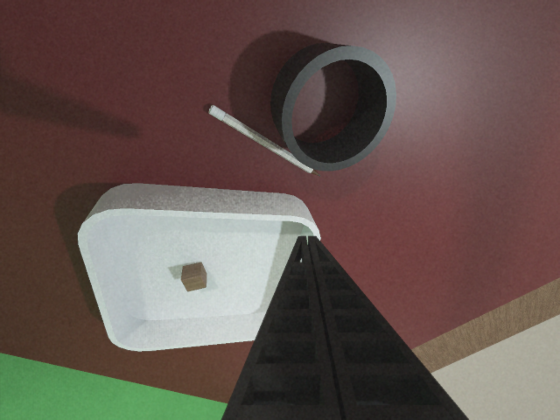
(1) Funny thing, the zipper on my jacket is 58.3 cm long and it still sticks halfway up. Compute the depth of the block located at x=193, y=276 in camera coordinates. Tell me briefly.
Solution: In camera coordinates, the block located at x=193, y=276 has a depth of 28.9 cm.
